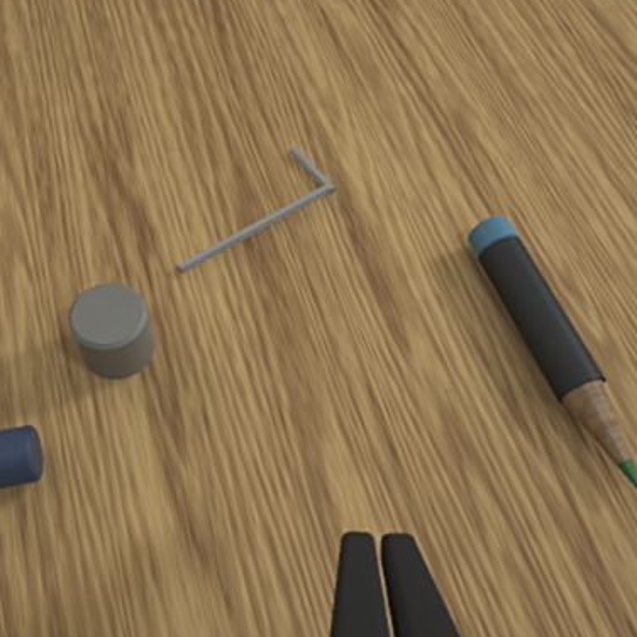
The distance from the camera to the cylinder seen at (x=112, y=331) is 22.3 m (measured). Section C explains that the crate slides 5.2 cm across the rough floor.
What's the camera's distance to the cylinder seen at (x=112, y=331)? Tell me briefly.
I think there's been a mix-up: it looks like 22.3 cm, not 22.3 m.
